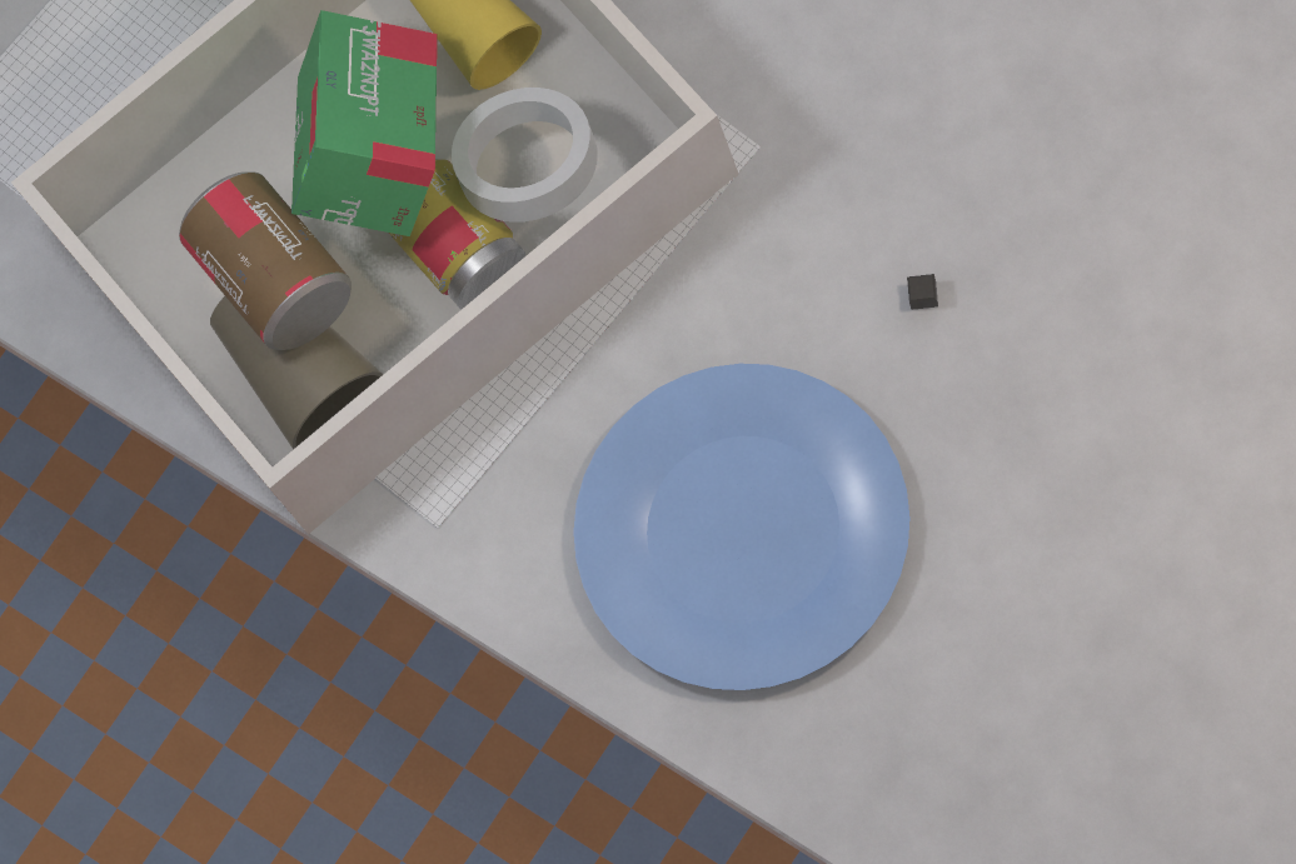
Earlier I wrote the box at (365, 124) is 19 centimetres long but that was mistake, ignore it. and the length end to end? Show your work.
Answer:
Depth ≈ 309.0 cm
Edge pixels: (361, 227), (371, 21)
Span in the image = √((371 - 361)² + (227 - 21)²) = 206 px
Focal length ≈ 4430 px
Real span = depth · span in the image / focal length = 309.0 · 206 / 4430 = 14.4 cm
